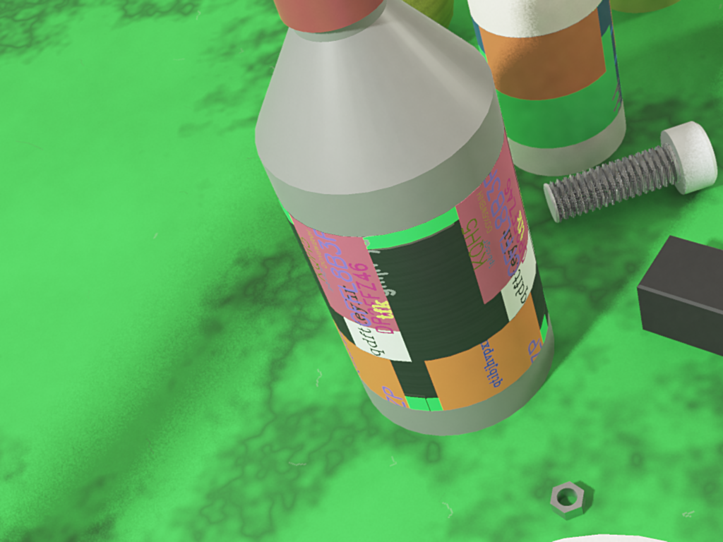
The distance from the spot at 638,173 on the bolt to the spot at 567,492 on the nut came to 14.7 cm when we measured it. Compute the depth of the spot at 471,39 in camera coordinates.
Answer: 60.5 cm
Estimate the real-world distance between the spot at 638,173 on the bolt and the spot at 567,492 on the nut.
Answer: 14.7 cm
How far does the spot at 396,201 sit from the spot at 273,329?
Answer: 17 cm
